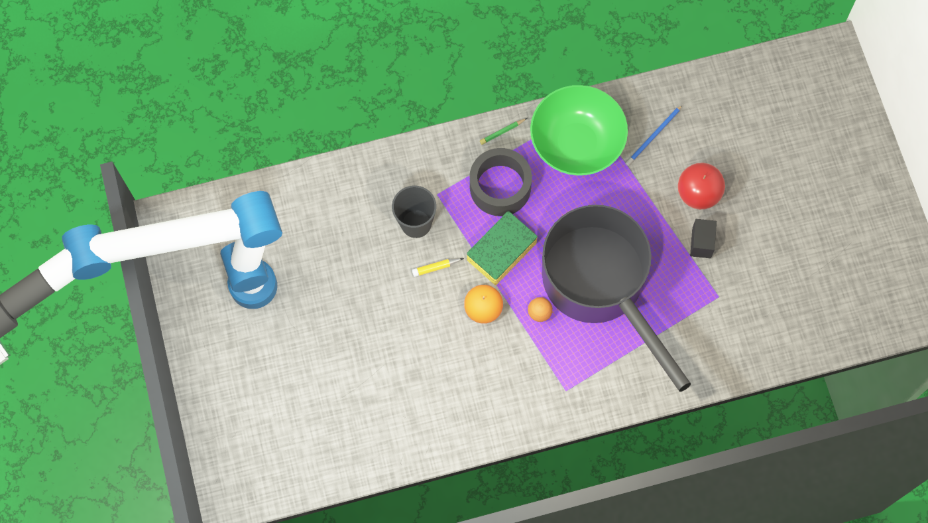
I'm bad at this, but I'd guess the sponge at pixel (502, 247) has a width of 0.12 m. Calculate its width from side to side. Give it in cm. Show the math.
Distance ≈ 258.4 cm
Opposite edges: (486, 233), (517, 262)
Apparent size = √((517 − 486)² + (262 − 233)²) = 42 px
Focal length ≈ 1610 px
Real size = distance × apparent size / focal length = 258.4 × 42 / 1610 = 6.7 cm
